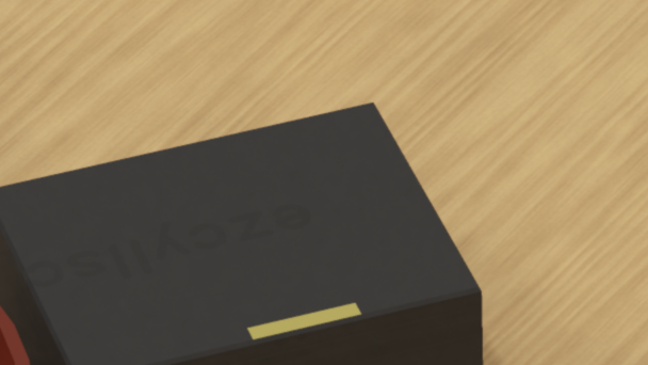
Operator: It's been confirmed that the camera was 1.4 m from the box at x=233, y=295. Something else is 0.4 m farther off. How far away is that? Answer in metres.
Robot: 1.8 m.
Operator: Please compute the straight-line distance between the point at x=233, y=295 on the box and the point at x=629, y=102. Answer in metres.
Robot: 0.14 m.
